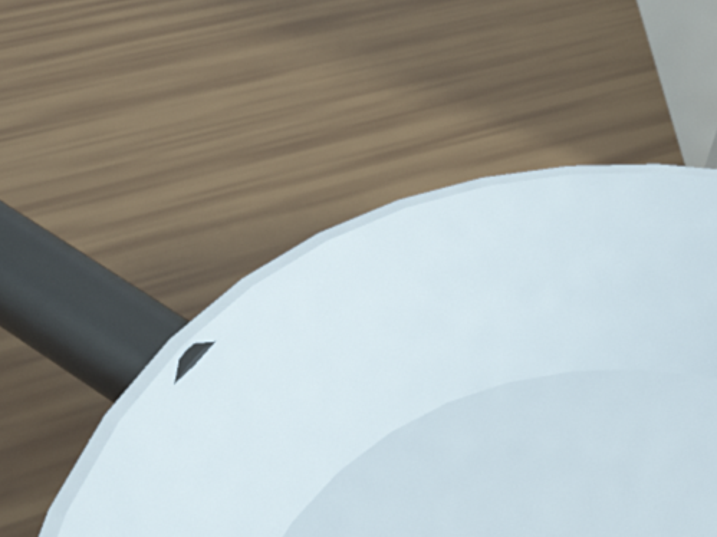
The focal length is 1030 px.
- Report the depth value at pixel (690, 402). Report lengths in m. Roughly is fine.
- 0.24 m
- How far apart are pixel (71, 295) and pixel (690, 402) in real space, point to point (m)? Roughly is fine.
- 0.14 m
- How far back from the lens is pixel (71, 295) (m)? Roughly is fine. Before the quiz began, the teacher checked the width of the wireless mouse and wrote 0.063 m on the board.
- 0.2 m
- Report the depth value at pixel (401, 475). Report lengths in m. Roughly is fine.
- 0.22 m
